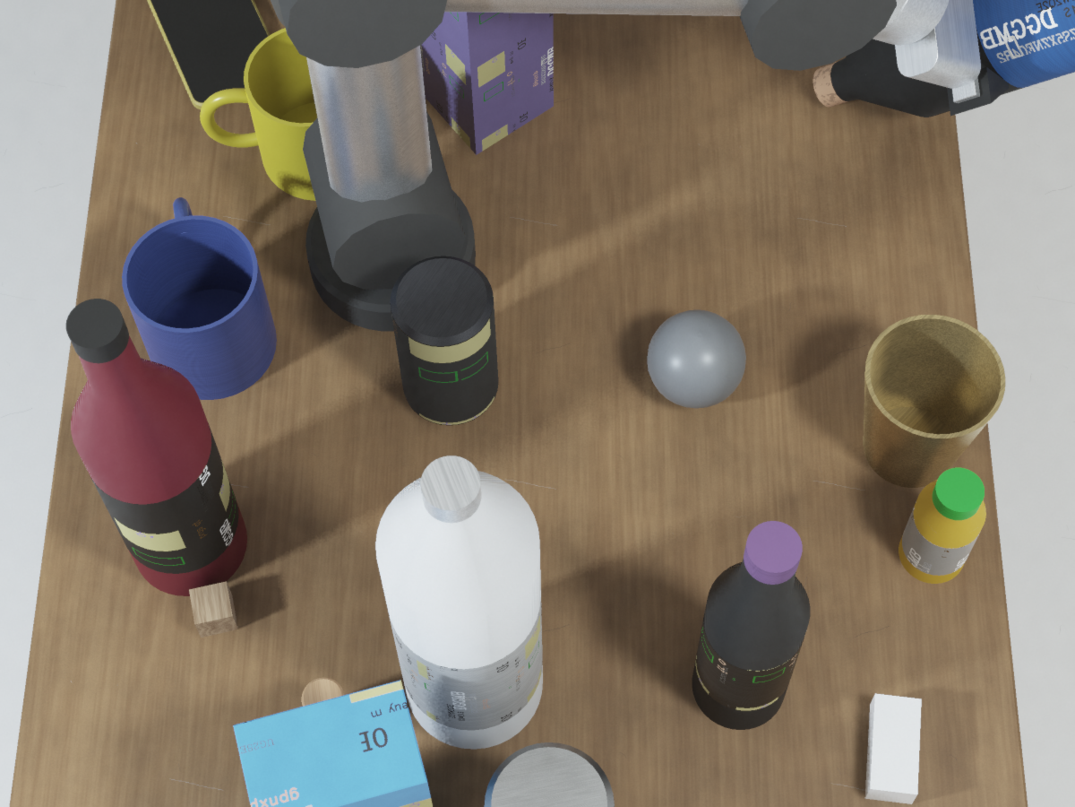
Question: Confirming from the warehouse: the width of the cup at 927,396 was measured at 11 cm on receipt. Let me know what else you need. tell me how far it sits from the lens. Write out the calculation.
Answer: Actual size ≈ 11.0 cm (given)
Endpoints: (867, 459), (974, 329)
Apparent size = sqrt((974 - 867)^2 + (459 - 329)^2) = 168 px
Focal length ≈ 1950 px
Depth = focal length * actual size / apparent size = 1950 * 11.0 / 168 = 127.7 cm
